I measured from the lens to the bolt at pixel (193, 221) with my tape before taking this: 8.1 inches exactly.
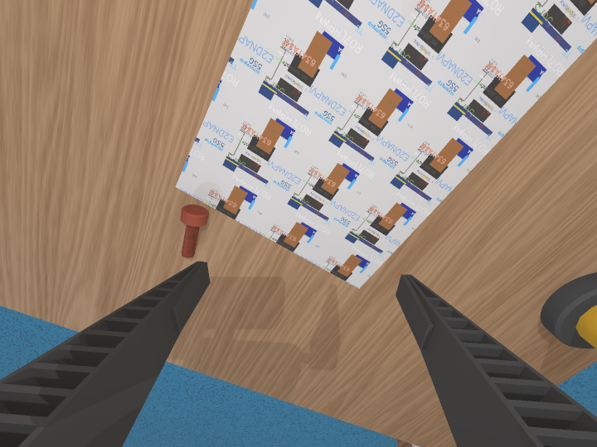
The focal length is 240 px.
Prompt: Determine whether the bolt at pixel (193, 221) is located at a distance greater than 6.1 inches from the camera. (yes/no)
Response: yes

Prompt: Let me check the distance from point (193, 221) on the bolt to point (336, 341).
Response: around 8.6 inches

